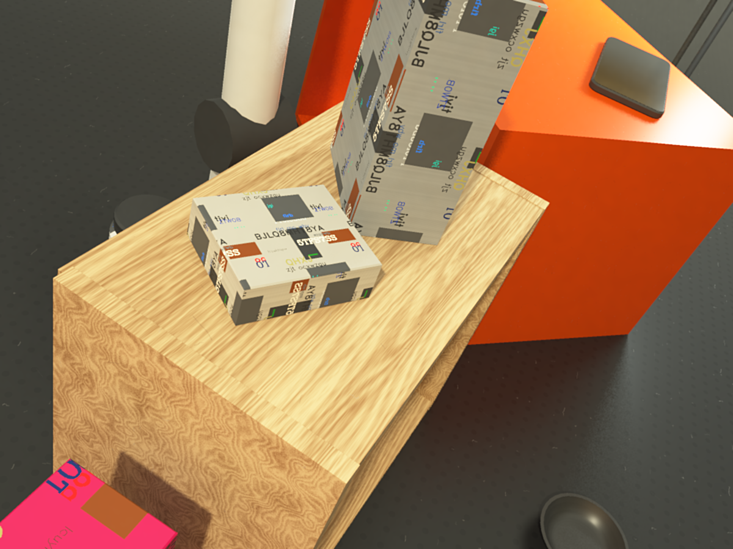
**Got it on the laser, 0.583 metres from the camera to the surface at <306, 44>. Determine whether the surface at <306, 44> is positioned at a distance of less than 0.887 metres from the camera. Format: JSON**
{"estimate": true}

